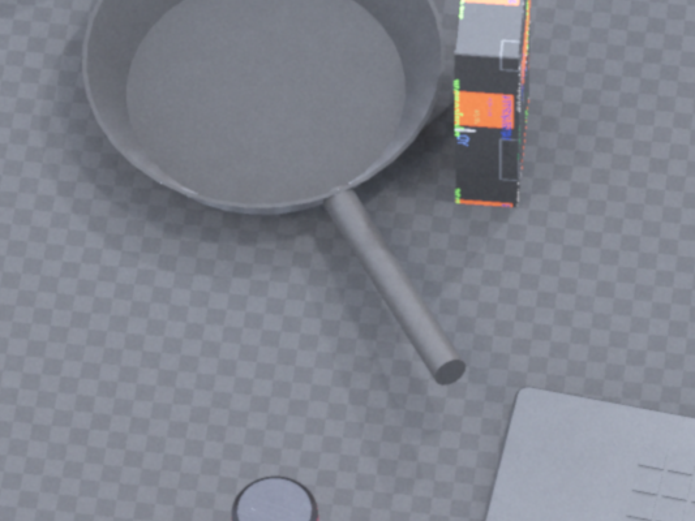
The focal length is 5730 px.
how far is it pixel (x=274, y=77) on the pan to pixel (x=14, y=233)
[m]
0.21 m

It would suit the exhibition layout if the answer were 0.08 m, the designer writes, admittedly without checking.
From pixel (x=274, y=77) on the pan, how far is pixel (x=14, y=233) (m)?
0.21 m

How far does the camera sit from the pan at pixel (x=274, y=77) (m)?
3.81 m

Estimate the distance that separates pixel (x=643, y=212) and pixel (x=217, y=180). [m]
0.28 m

